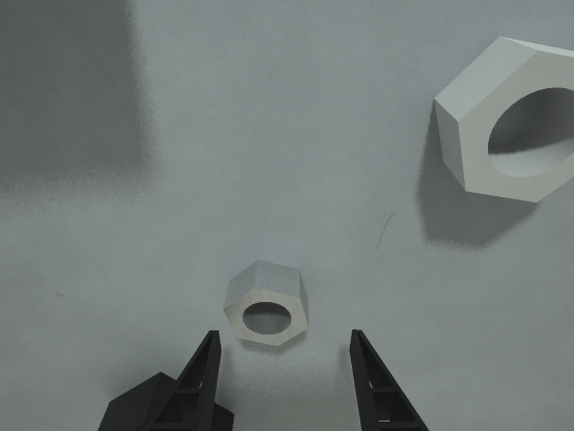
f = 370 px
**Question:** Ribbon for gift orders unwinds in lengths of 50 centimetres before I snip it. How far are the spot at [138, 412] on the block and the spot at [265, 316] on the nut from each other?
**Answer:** Around 7.2 centimetres.

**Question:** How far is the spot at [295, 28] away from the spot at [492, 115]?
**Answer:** Just about 4.8 centimetres.

